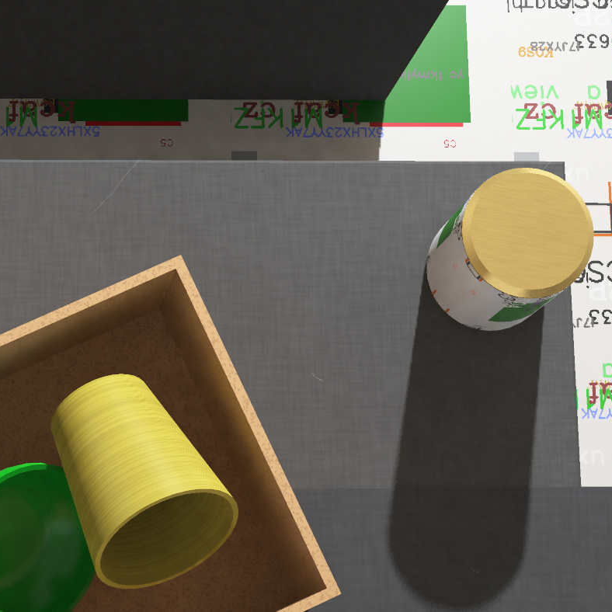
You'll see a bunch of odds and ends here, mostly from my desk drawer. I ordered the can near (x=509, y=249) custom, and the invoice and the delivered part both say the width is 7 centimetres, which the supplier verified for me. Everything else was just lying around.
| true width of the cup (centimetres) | 7 |
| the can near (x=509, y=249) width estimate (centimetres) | 7 |
